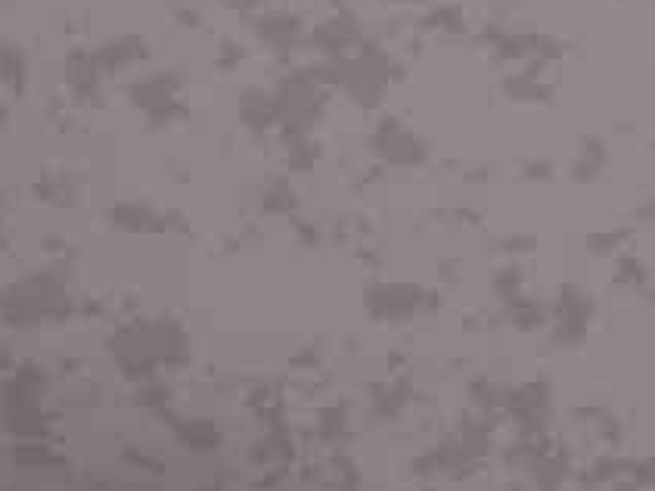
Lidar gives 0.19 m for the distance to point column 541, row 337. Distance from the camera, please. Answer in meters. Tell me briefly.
Point column 541, row 337 has a depth from the camera of 0.19 m.
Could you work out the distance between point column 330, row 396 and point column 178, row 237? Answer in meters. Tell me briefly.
Measured in 3D, the distance from point column 330, row 396 to point column 178, row 237 is 0.03 m.
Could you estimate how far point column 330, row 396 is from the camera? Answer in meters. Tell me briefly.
The distance from the camera to point column 330, row 396 is 0.19 m.
